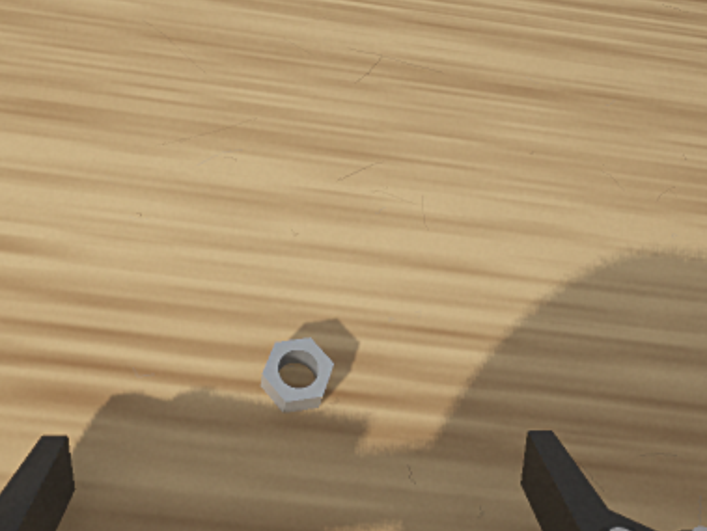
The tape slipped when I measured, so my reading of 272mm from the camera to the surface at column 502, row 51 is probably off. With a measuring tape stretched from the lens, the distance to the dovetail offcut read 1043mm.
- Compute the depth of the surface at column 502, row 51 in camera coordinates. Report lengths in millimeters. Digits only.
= 262
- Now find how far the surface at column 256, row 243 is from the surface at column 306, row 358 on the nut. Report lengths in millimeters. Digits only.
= 41
